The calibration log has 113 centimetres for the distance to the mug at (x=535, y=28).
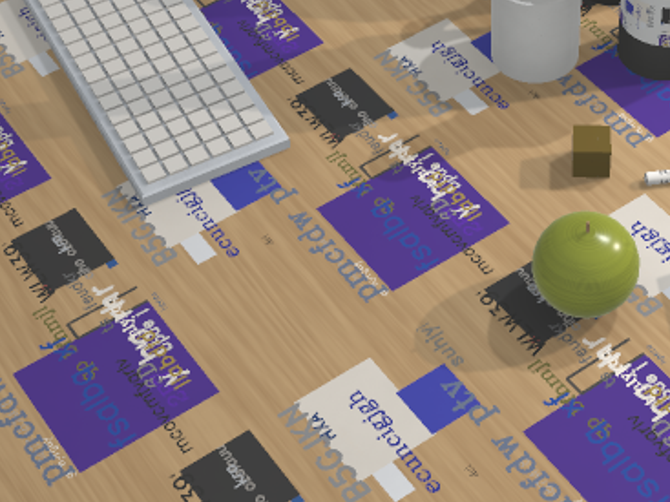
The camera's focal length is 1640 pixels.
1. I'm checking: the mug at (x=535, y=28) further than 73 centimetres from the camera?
Yes
